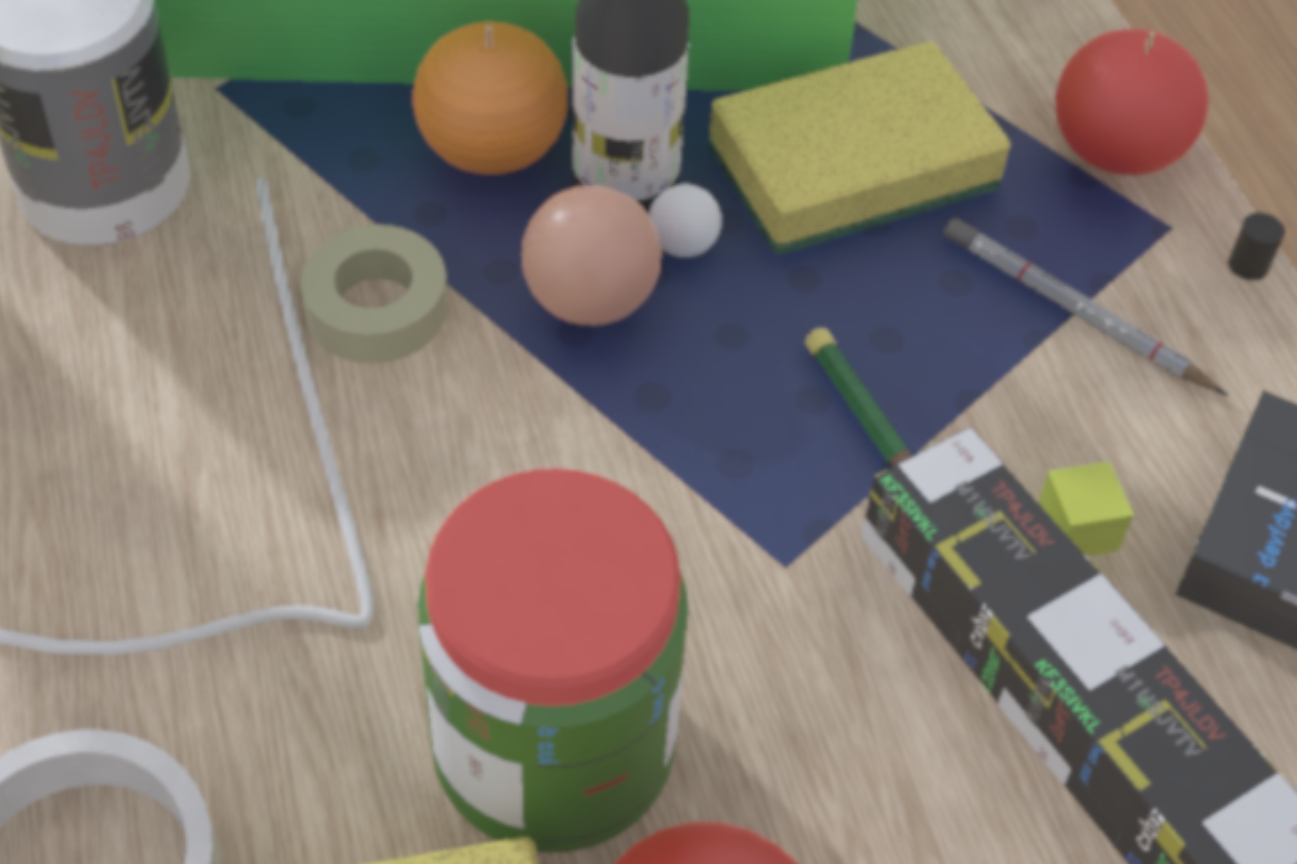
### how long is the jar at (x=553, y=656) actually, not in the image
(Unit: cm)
13.1 cm

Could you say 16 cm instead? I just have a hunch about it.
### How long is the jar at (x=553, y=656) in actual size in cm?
13.1 cm

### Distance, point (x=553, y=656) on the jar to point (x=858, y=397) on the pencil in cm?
23.6 cm

